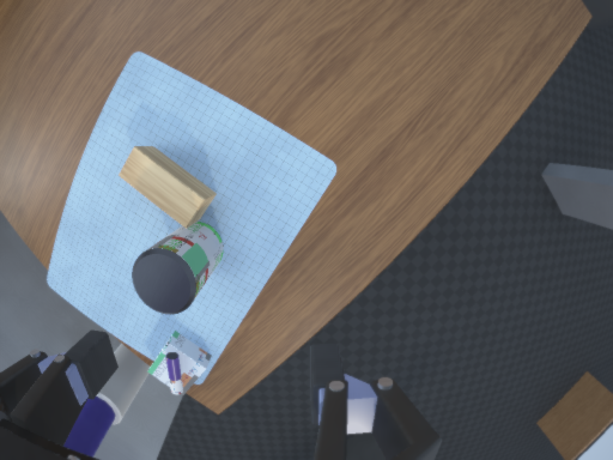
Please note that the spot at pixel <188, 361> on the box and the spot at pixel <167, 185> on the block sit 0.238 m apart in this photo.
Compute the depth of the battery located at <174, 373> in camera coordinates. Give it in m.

about 0.365 m

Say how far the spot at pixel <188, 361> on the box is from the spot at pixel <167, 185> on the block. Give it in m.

0.238 m

